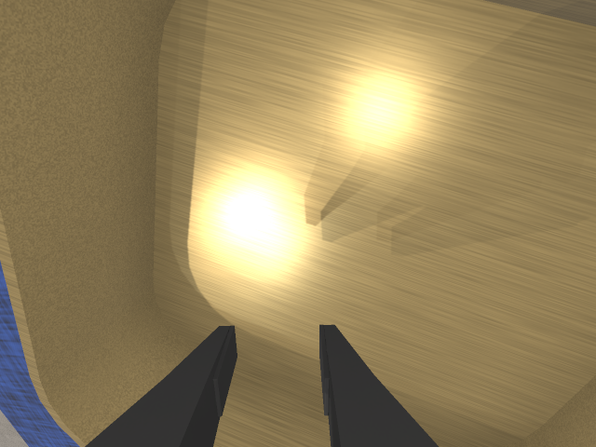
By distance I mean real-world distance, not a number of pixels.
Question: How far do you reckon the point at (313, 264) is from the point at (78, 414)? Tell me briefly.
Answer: About 140 millimeters, straight-line.

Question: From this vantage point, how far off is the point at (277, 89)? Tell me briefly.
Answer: Roughly 137 millimeters.

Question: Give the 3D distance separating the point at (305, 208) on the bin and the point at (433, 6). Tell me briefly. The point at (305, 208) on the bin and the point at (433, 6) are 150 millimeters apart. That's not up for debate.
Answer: According to the information above, 150 millimeters.

